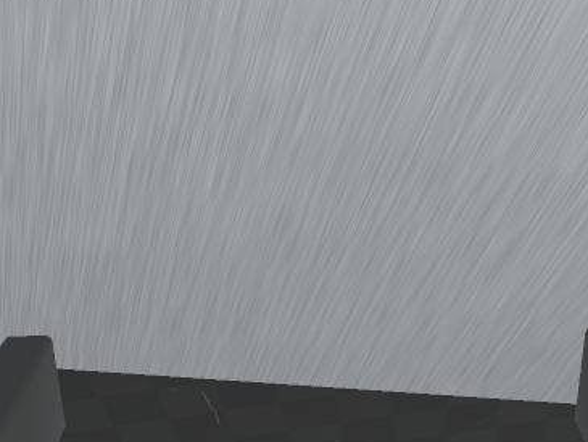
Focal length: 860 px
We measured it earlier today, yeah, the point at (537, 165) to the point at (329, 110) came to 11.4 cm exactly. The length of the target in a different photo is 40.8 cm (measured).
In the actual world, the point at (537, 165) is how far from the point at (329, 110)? 11.4 cm
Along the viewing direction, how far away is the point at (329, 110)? 38.6 cm
